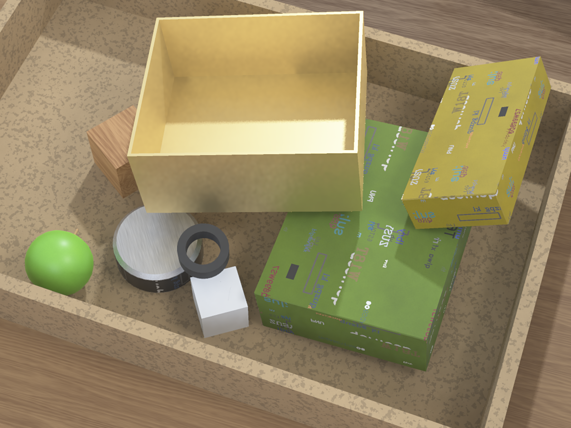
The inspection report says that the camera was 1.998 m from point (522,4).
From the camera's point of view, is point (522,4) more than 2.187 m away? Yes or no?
no
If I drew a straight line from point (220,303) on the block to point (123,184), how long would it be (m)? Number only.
0.149
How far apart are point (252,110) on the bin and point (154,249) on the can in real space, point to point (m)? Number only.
0.147
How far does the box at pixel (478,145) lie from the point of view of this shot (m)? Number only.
0.812
